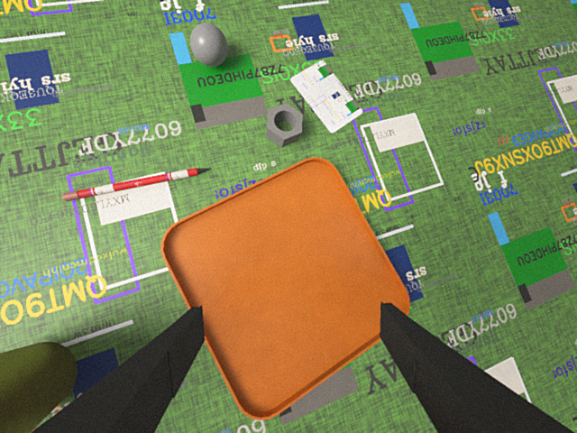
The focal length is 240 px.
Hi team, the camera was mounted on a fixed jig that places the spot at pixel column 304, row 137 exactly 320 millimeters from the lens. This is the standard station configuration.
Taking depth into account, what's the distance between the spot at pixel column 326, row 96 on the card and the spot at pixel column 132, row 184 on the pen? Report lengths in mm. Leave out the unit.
267
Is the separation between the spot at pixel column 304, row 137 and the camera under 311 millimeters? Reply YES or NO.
NO
